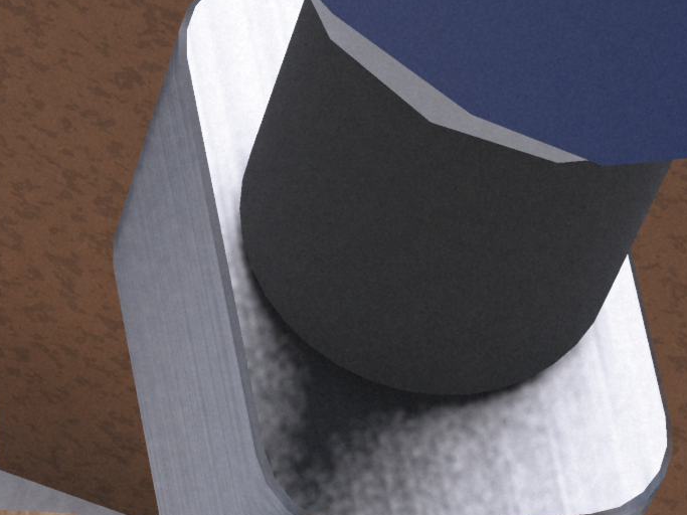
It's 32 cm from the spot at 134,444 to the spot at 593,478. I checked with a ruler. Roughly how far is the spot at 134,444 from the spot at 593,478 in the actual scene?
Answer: 32 cm.
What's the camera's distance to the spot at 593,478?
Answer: 71.5 cm.
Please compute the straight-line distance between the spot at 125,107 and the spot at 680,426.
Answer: 10.9 cm.
